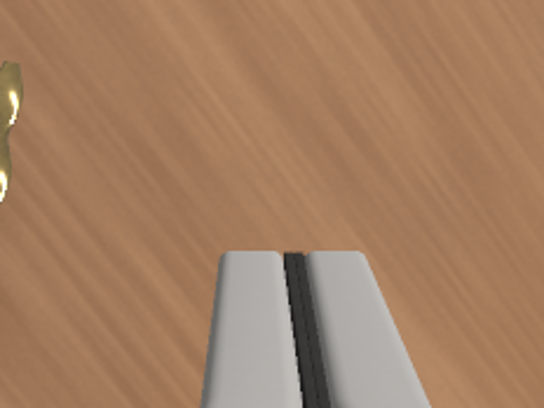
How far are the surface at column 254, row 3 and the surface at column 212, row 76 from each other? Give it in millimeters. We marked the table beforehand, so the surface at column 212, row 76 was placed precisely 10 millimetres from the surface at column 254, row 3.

10

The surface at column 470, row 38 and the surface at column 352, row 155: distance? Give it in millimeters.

21

